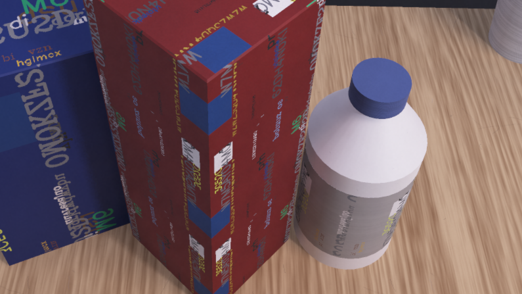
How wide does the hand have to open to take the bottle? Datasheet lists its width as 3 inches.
3 inches.

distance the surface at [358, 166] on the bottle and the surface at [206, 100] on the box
6.1 inches.

